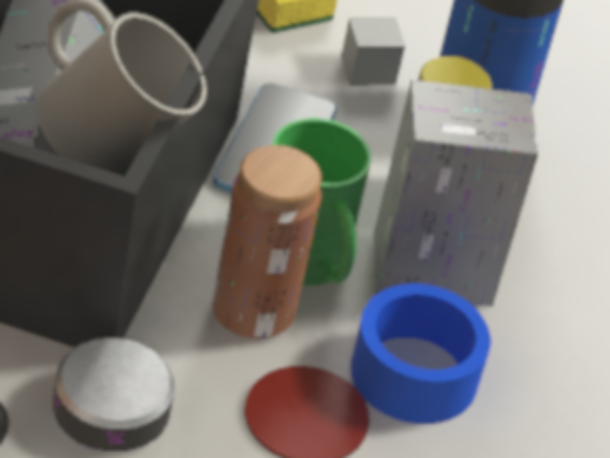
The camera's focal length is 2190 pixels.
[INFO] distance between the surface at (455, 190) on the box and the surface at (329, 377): 0.17 m
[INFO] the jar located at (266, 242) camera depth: 1.59 m
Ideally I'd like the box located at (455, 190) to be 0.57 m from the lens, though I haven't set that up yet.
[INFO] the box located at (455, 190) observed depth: 1.64 m
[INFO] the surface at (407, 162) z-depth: 1.63 m
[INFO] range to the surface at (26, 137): 1.63 m
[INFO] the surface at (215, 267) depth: 1.71 m
